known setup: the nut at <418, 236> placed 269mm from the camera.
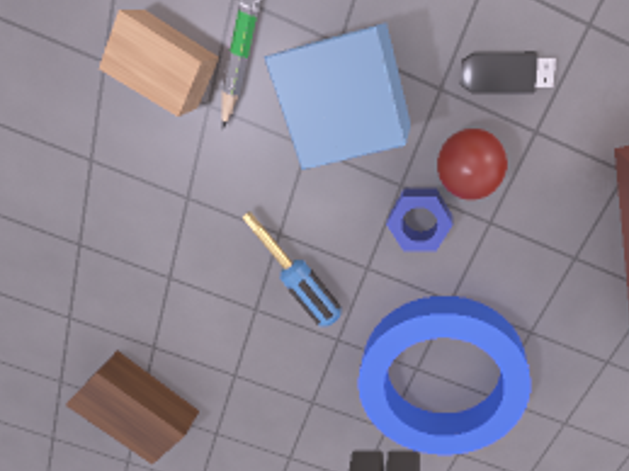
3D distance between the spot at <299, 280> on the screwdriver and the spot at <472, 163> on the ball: 101mm
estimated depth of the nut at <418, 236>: 269mm
